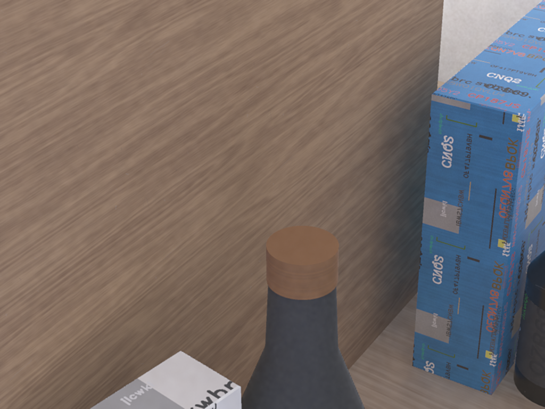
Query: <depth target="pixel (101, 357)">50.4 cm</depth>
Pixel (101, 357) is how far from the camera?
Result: 50.4 cm
